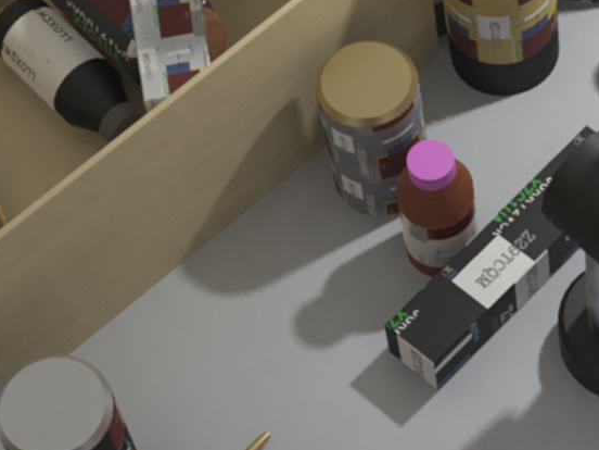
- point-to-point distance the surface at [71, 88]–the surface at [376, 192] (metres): 0.23
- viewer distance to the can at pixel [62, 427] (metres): 1.49
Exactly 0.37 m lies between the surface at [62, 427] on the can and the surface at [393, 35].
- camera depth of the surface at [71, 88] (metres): 1.7
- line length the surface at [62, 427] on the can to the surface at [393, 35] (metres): 0.37
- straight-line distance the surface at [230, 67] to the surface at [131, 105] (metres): 0.16
